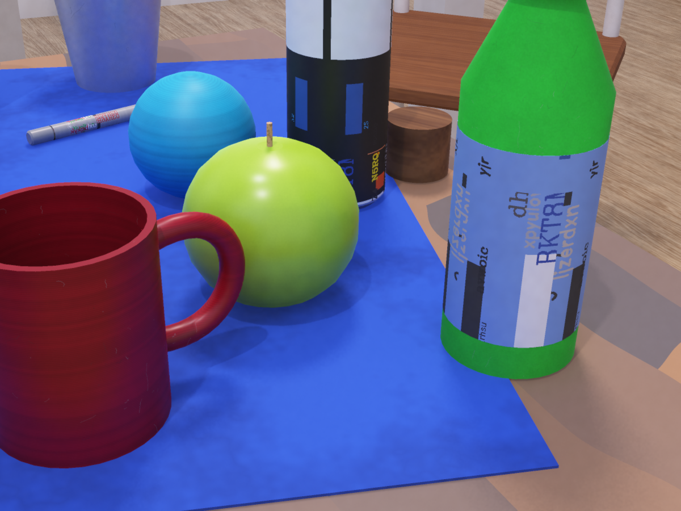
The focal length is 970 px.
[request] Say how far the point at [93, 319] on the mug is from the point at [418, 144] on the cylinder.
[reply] 10.6 inches.
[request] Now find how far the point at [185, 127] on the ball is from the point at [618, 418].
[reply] 9.8 inches.
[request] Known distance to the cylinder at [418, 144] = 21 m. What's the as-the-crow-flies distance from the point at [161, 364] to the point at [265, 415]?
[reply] 1.7 inches.
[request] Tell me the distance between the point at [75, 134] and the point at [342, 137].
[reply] 7.8 inches.
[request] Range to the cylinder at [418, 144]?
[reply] Roughly 21 inches. The 21 m figure must have the wrong number or unit.
